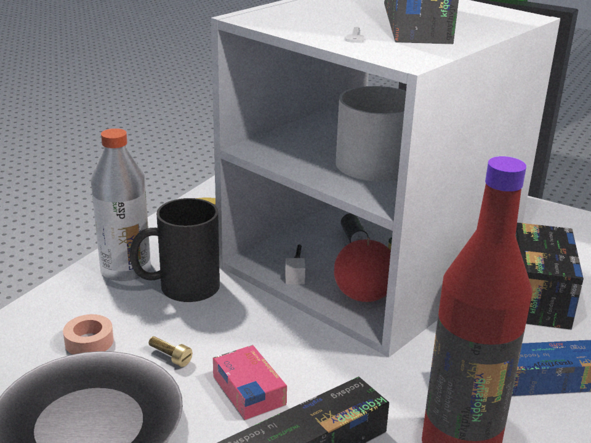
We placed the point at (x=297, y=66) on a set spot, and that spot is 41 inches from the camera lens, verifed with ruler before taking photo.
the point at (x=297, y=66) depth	41 inches.
